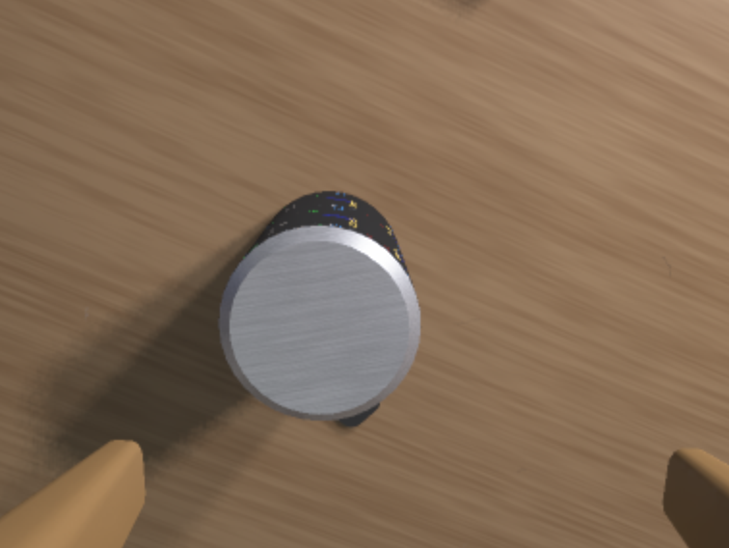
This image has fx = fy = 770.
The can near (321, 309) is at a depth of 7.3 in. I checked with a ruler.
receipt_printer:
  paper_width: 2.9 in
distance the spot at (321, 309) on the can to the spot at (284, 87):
4.2 in
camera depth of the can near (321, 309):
7.3 in
